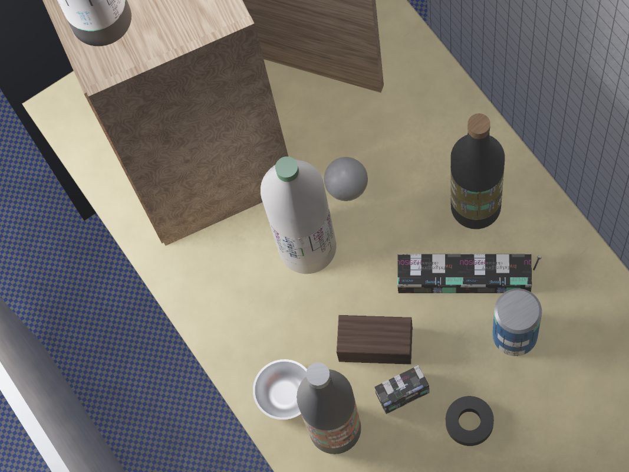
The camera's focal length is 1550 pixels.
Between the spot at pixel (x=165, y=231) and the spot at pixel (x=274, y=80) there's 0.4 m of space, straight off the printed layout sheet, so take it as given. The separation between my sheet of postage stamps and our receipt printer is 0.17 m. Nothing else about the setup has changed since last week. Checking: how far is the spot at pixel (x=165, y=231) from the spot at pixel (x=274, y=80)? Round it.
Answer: 0.4 m.
